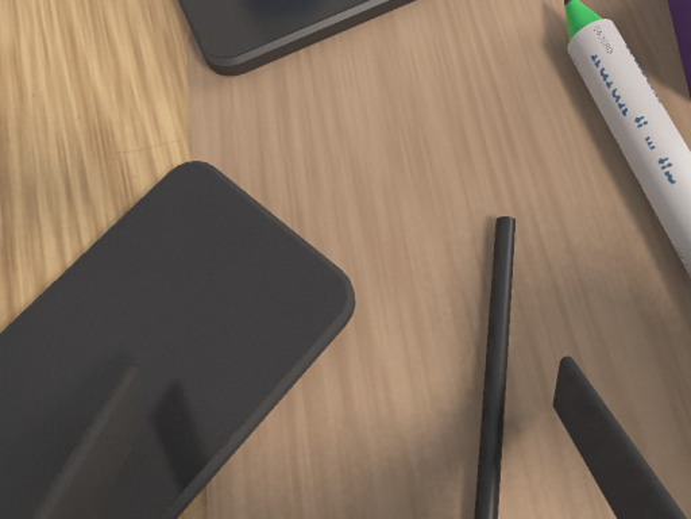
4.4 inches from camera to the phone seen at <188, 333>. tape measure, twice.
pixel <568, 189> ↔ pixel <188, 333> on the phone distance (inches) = 3.6
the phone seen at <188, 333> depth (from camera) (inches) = 4.4
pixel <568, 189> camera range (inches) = 4.8
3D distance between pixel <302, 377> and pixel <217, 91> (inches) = 3.2
